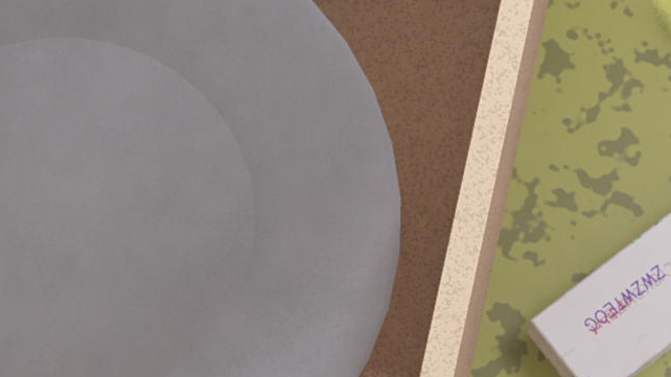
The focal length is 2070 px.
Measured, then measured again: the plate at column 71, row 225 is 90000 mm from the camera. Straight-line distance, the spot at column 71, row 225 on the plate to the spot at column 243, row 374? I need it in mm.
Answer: about 79 mm
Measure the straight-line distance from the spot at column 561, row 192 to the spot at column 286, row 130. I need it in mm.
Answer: about 222 mm
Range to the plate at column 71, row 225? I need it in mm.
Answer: I think there's been a mix-up: it looks like 697 mm, not 90000 mm.
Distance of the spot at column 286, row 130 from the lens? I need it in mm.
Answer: about 697 mm
